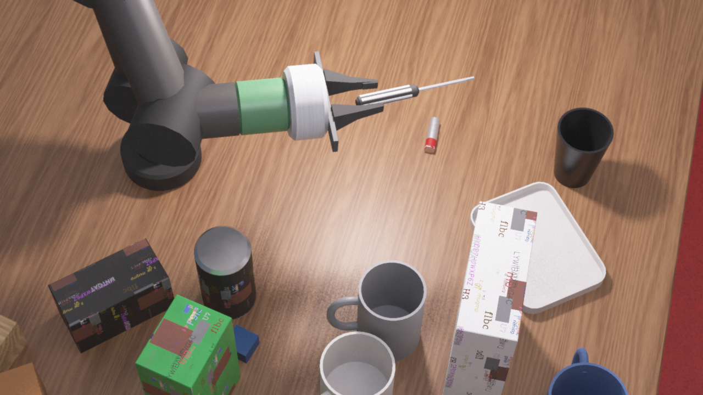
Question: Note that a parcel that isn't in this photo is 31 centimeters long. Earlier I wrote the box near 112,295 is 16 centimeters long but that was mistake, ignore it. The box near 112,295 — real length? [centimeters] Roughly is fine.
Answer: Around 13 centimeters.

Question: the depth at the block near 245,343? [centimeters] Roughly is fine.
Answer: Around 143 centimeters.

